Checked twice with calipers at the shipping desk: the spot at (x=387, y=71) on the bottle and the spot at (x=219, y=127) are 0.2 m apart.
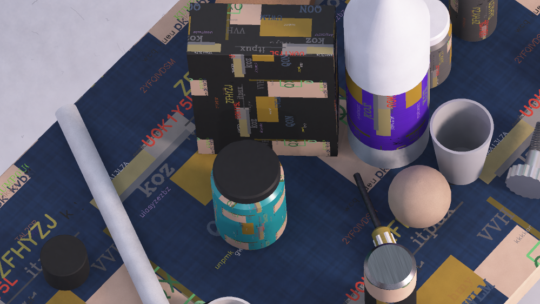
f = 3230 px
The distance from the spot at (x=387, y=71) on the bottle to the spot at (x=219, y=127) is 0.2 m.
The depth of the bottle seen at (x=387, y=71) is 2.8 m.
